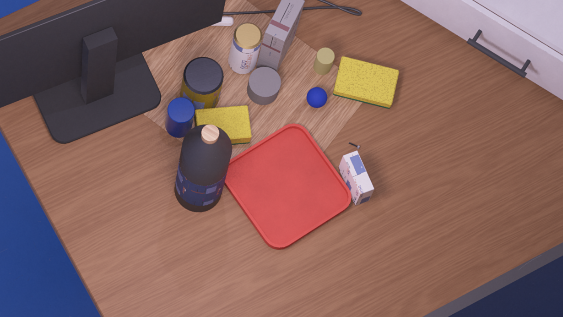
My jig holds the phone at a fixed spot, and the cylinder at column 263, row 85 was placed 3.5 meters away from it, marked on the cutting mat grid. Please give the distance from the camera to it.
3.5 meters.
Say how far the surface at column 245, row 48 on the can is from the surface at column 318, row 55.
It comes to 0.15 meters.
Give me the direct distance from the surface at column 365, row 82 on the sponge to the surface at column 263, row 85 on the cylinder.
Straight line: 0.18 meters.
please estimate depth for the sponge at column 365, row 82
3.54 meters.
